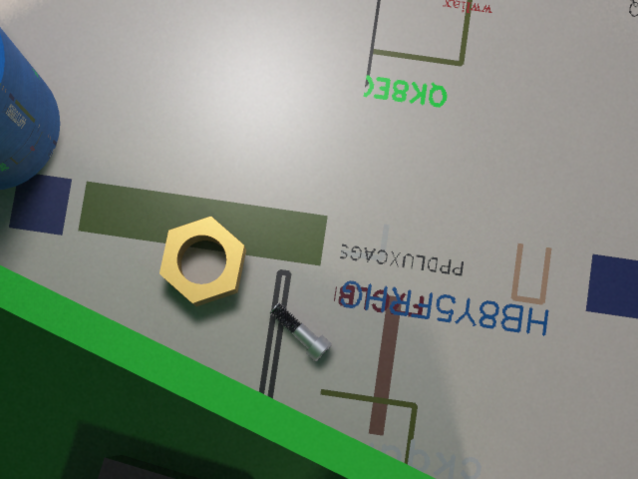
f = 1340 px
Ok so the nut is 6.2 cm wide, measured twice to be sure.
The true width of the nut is 6.2 cm.
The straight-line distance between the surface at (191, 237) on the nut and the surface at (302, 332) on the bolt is 9.9 cm.
